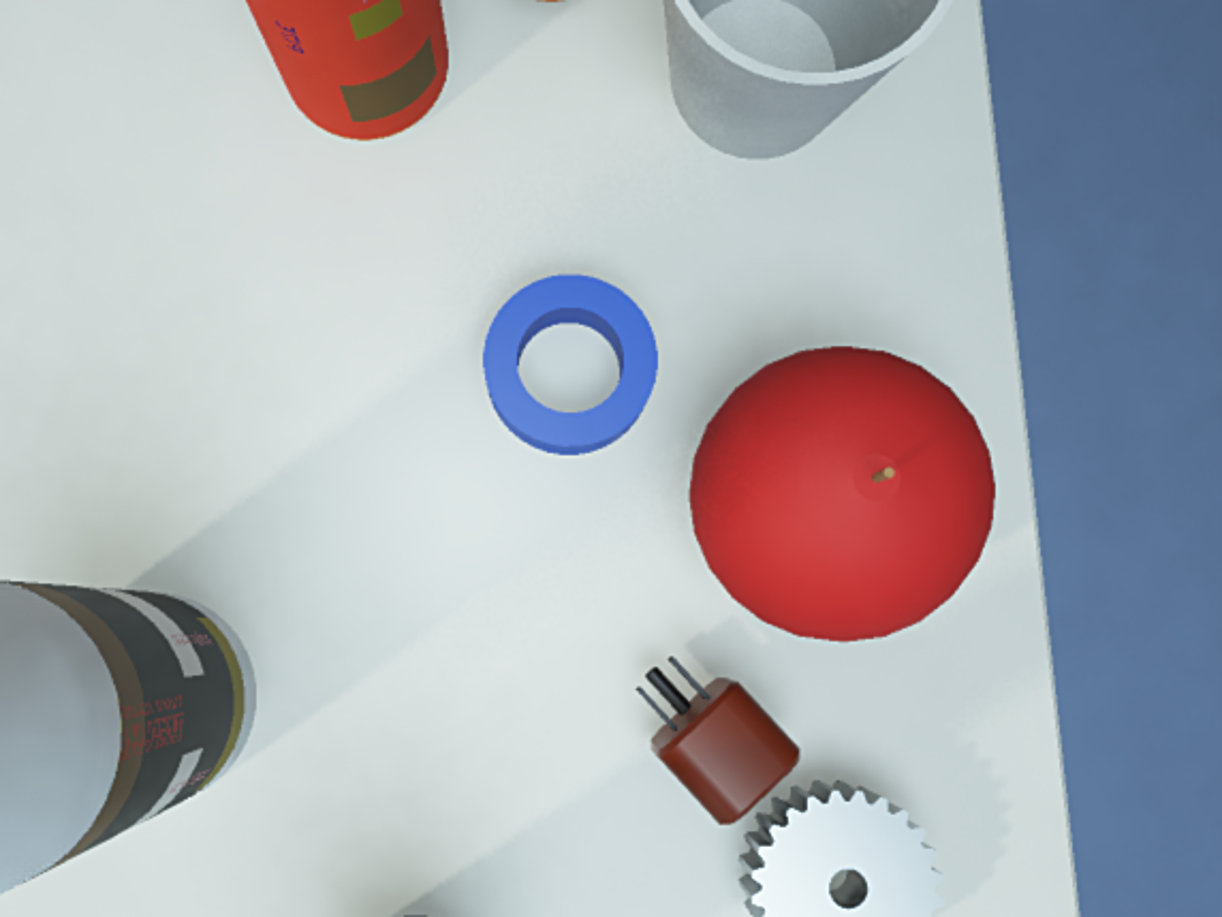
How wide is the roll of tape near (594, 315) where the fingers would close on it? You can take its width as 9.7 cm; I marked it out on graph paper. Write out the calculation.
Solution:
True size = 9.7 cm (as stated)
Answer: 9.7 cm
